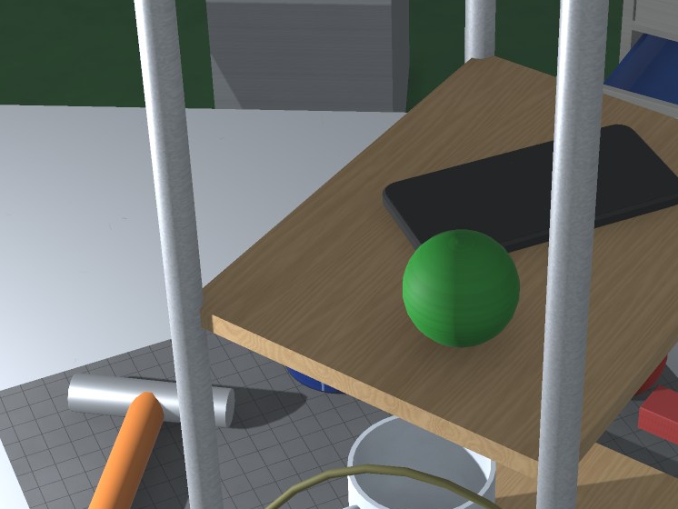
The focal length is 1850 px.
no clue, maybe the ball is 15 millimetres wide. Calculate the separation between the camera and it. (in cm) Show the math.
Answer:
True size ≈ 5.5 cm
Endpoints: (403, 288), (519, 288)
Size in pixels = 519 − 403 = 116 px
Distance = focal length × true size ÷ size in pixels = 1850 × 5.5 ÷ 116 = 87.7 cm
